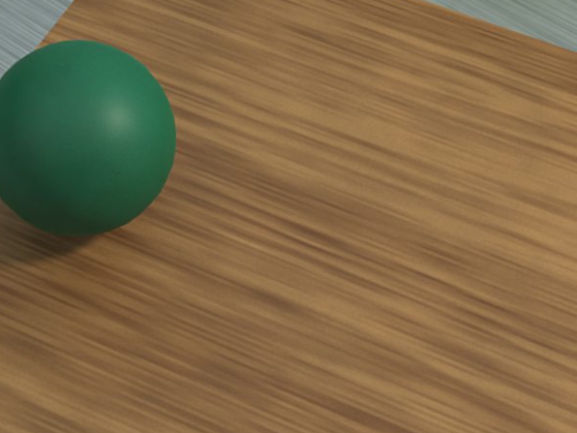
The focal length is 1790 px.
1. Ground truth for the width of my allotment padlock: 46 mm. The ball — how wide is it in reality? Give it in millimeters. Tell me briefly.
Approximately 65 mm.
